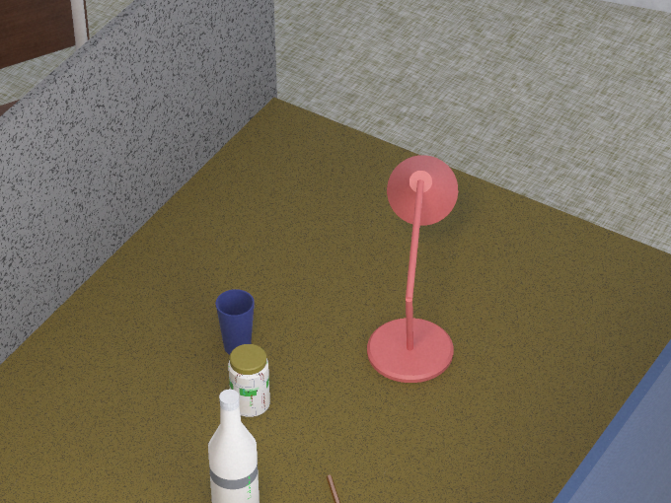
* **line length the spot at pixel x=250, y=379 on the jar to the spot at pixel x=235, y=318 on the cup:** 0.14 m
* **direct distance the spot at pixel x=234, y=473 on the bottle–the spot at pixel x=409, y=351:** 0.52 m
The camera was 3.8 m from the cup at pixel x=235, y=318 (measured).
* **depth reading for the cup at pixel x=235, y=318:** 3.8 m
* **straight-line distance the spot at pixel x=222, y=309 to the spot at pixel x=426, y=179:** 0.42 m
